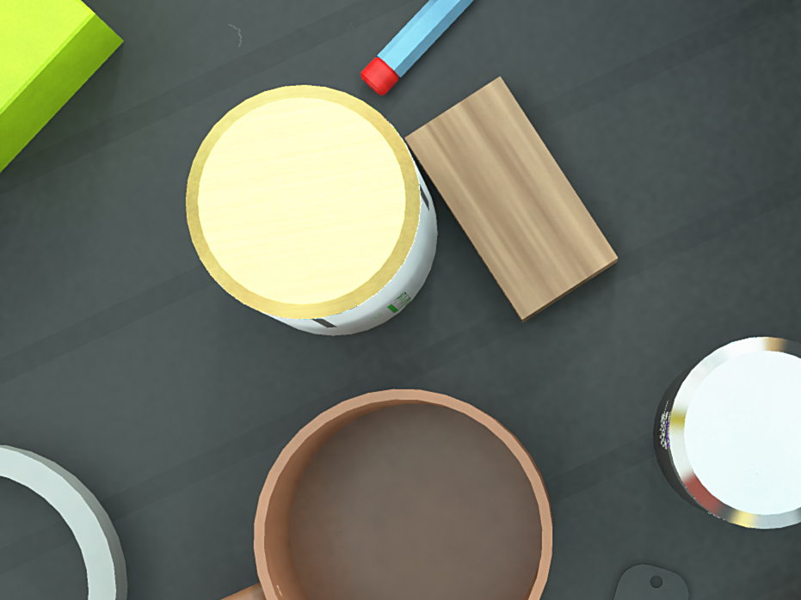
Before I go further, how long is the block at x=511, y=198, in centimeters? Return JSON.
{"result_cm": 6.9}
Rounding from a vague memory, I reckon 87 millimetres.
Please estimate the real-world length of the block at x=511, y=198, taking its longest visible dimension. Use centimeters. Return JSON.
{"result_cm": 6.9}
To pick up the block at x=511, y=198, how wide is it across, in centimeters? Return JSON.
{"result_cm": 3.6}
